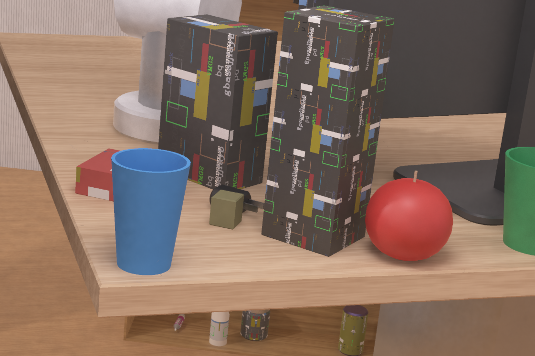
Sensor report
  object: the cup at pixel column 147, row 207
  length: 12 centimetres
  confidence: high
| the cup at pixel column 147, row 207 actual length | 12 centimetres |
